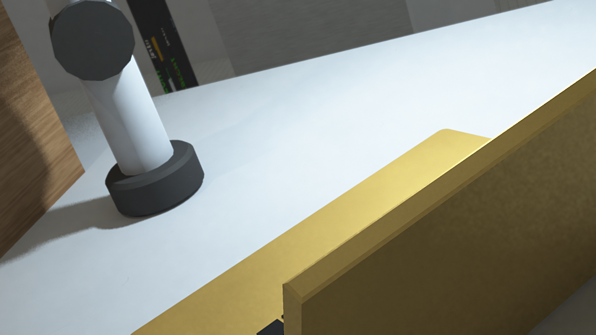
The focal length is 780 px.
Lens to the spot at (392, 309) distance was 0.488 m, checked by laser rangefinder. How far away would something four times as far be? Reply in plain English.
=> That would be 1.952 m.
